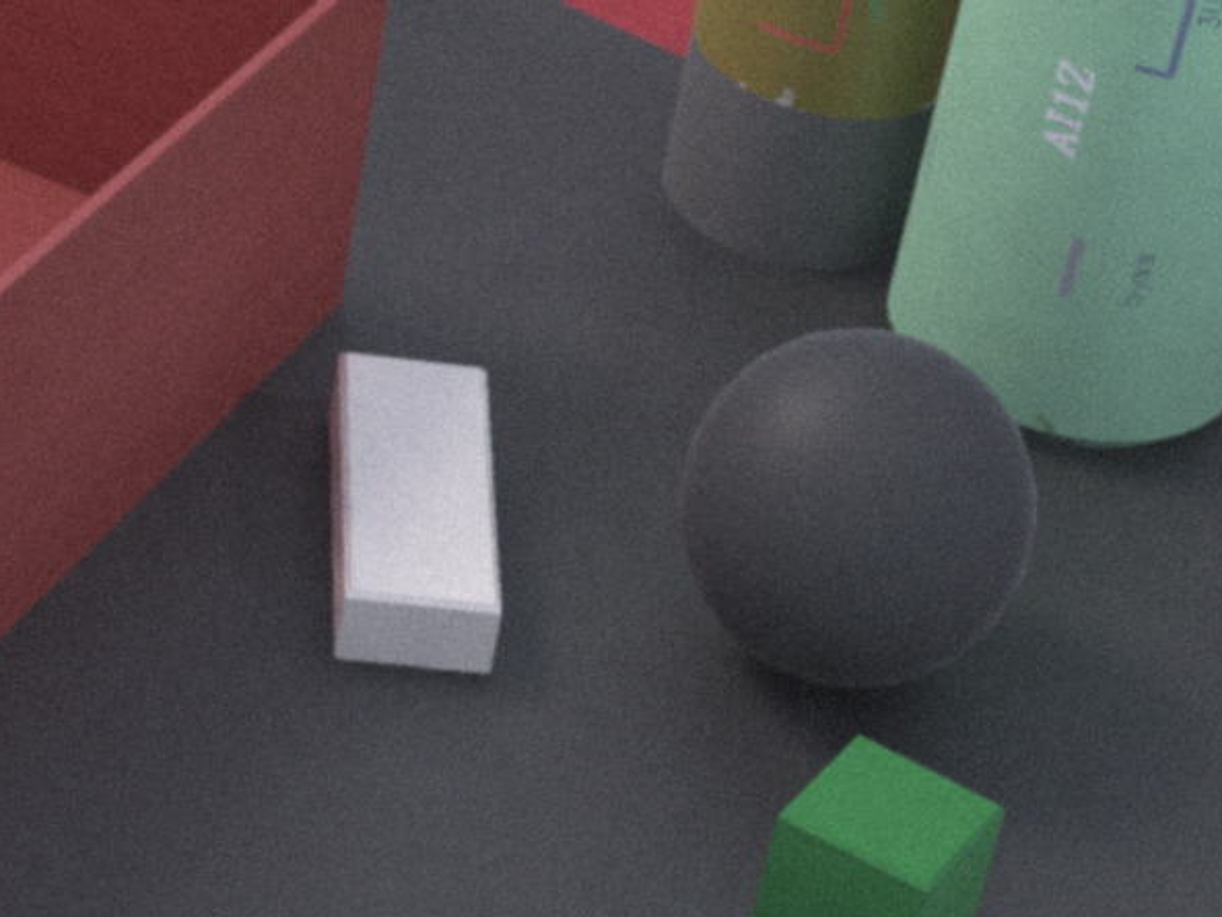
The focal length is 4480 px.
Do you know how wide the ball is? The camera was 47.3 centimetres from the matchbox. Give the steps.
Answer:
Depth ≈ 87.7 cm
Endpoints: (721, 624), (992, 392)
Apparent span = √((992 - 721)² + (624 - 392)²) = 357 px
Real span = depth × apparent span / focal length = 87.7 × 357 / 4480 = 7.0 cm
